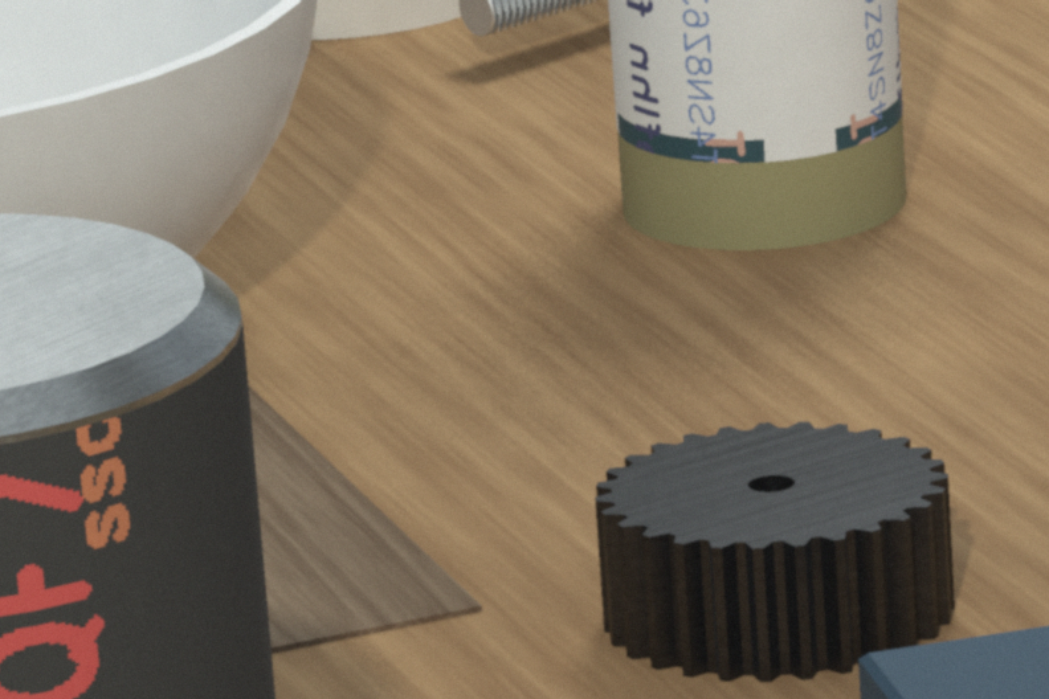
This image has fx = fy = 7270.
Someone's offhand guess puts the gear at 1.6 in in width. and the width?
Just about 2 in.
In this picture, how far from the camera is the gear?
Looks like 39.7 in.
